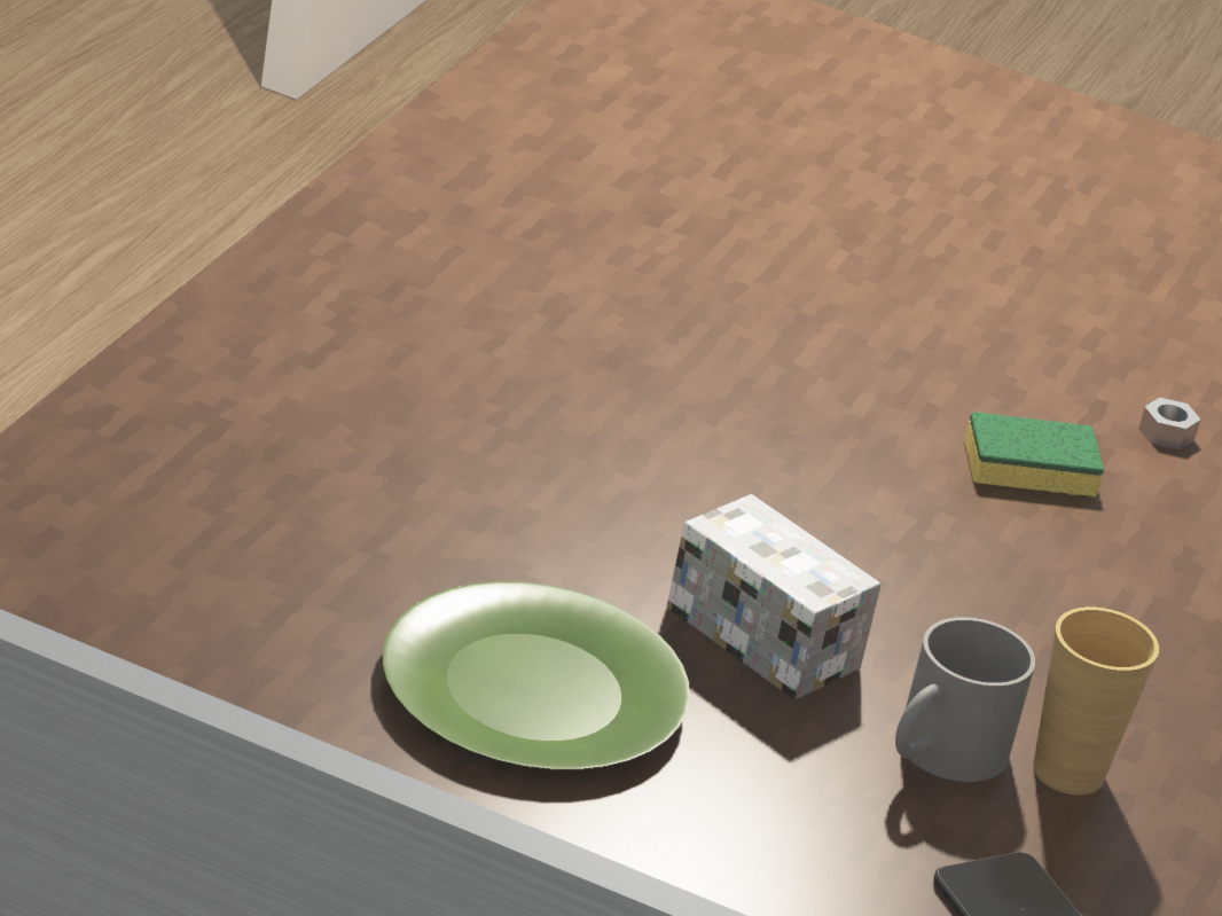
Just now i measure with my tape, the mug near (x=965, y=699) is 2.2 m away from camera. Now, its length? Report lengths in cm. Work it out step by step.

Distance = 220.0 cm (from the question)
Endpoints: (943, 776), (988, 621)
Span in pixels = √((988 - 943)² + (776 - 621)²) = 161 px
Focal length ≈ 3710 px
Physical span = distance · span in pixels / focal length = 220.0 · 161 / 3710 = 9.5 cm
